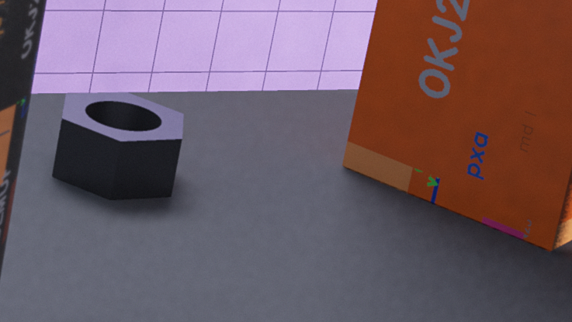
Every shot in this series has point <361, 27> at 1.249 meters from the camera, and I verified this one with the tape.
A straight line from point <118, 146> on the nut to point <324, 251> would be 0.06 meters long.
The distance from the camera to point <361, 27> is 1.249 meters.
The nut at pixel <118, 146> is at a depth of 0.723 meters.
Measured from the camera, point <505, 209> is 0.757 meters away.
